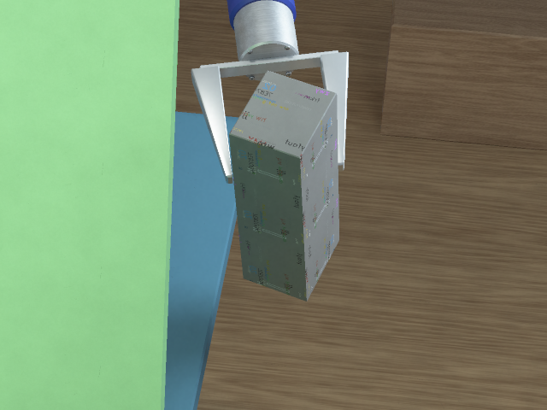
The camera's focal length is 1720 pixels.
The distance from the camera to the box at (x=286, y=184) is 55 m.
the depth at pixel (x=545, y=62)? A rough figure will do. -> 139 inches
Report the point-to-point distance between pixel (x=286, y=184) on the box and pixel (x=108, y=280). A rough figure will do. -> 15 inches
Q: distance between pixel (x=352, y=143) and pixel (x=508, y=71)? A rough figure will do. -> 14 inches
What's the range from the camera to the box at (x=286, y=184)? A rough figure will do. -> That 55 m doesn't fit this picture. I'd estimate 55 inches.
